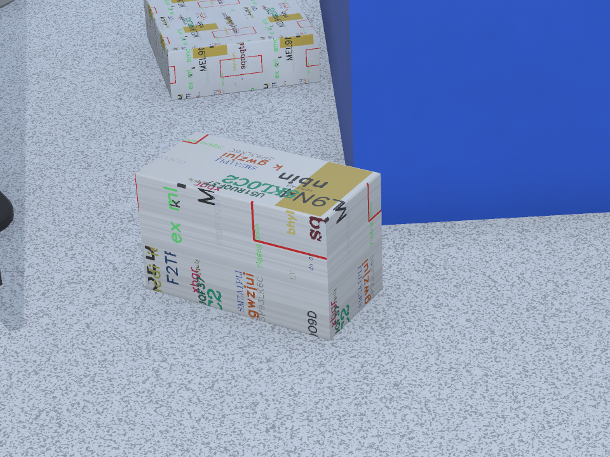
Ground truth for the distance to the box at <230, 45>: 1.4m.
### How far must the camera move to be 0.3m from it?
1.1m

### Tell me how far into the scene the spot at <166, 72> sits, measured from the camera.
approximately 1.419m

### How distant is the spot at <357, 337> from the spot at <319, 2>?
approximately 0.62m

